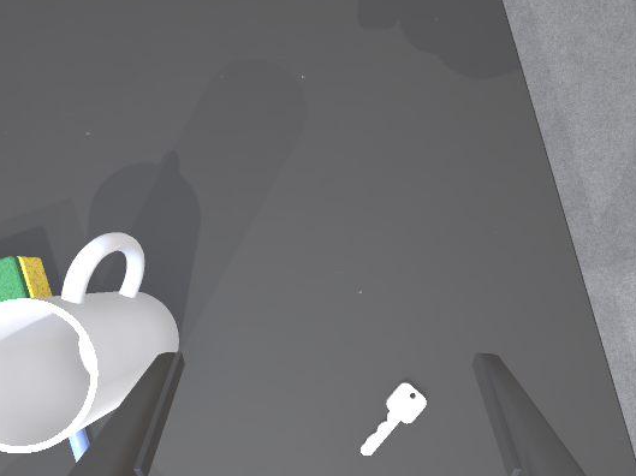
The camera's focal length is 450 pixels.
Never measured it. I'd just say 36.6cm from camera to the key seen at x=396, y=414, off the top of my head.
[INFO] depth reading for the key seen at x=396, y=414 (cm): 28.6
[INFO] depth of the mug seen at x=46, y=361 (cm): 26.5
